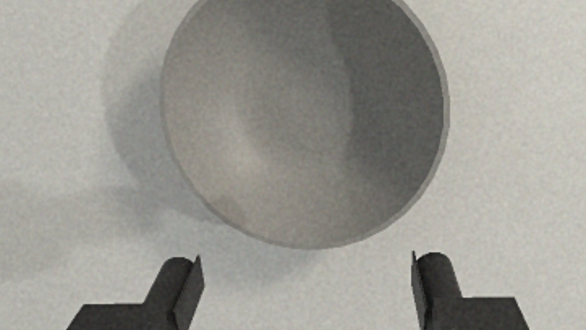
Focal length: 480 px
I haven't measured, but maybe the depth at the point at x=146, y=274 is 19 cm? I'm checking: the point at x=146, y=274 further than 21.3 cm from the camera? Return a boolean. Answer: True
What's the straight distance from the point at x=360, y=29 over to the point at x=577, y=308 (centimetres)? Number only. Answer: 20.3
